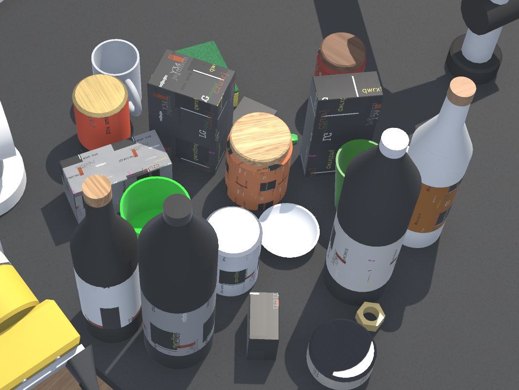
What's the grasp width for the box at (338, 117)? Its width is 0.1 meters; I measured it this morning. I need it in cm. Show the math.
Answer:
Actual span = 10.0 cm (your figure)
No estimate is needed, so the answer is 10.0 cm.
